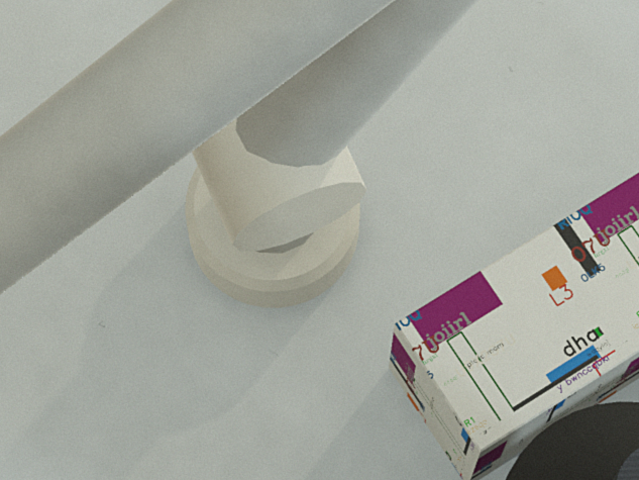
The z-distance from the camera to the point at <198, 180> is 972 millimetres.
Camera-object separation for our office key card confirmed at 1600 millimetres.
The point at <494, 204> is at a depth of 1006 millimetres.
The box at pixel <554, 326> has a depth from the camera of 909 millimetres.
